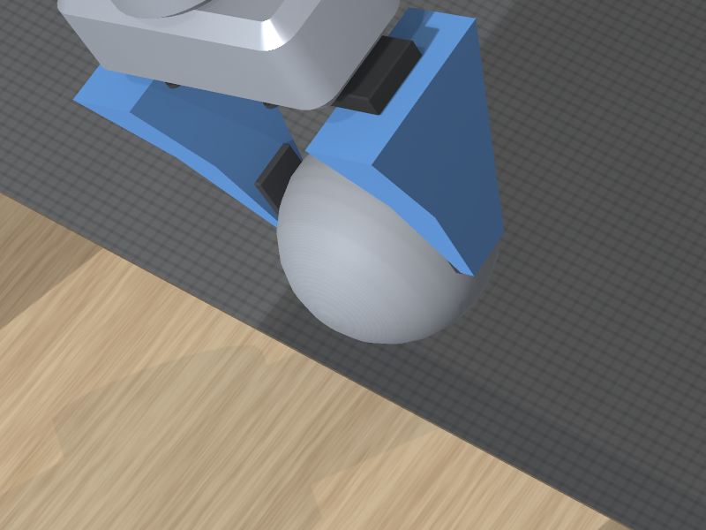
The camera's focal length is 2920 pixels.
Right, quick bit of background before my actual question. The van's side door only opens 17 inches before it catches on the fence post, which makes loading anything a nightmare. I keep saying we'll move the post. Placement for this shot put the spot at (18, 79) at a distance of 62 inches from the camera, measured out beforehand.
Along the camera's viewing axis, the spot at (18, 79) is 62 inches out.
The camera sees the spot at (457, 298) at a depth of 21 inches.
